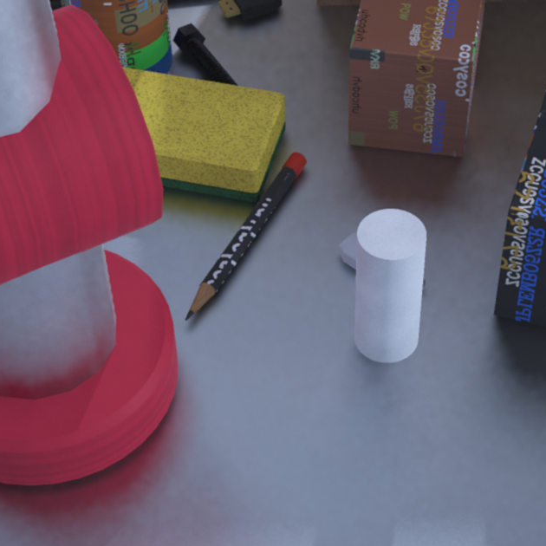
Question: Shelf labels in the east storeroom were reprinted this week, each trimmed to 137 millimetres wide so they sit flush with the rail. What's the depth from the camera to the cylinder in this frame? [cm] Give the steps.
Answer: Actual size: about 3.2 cm
Edges: (356, 284), (421, 287)
Apparent size = sqrt((421 - 356)^2 + (287 - 284)^2) = 65 px
Focal length: about 1460 px
Depth = focal length * actual size / apparent size = 1460 * 3.2 / 65 = 71.9 cm
